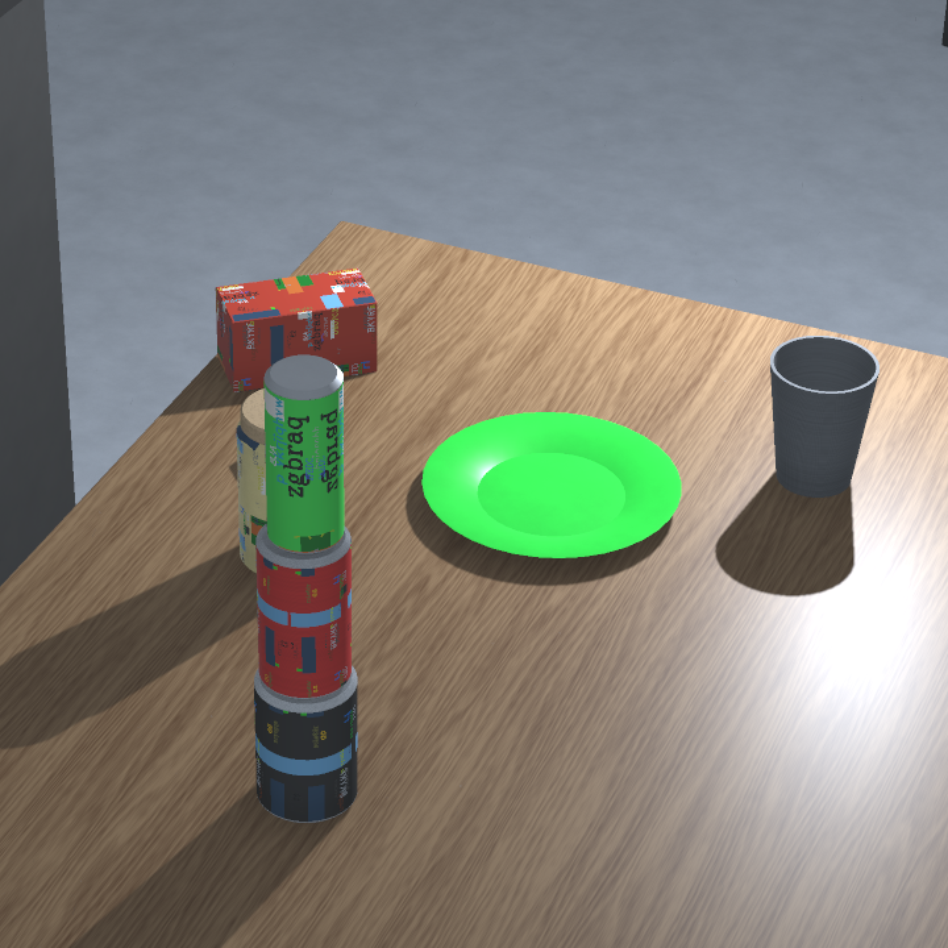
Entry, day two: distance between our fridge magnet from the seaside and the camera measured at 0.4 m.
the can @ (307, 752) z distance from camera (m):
2.2
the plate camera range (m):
2.6
